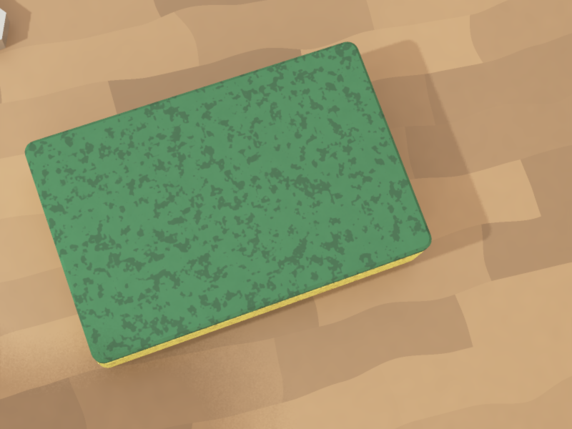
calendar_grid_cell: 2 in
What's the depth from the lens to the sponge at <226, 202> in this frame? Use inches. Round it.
About 14 in.
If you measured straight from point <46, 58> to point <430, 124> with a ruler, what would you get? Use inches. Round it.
About 5 in.
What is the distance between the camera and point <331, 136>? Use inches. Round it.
About 14 in.
